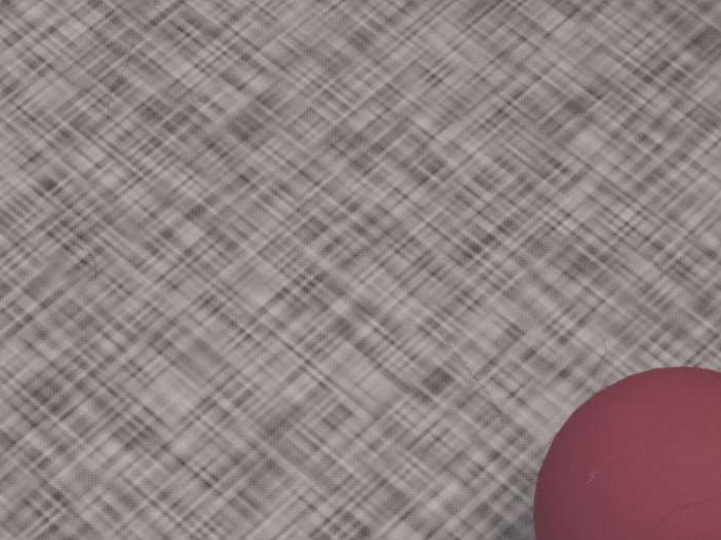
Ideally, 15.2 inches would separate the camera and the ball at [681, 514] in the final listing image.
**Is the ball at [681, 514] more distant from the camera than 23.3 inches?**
nope

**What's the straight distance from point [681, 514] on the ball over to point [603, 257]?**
3.2 inches

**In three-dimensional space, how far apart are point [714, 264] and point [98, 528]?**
4.2 inches

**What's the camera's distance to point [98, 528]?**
19.3 inches

